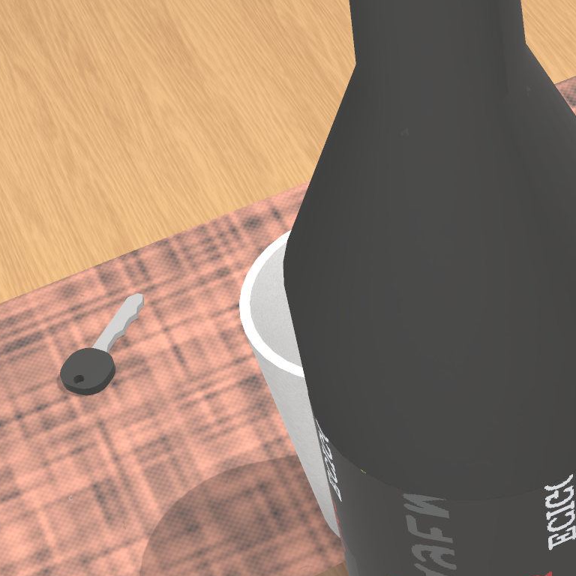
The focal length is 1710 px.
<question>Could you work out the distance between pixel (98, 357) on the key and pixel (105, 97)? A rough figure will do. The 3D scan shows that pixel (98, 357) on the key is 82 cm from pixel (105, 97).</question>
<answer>82 cm</answer>
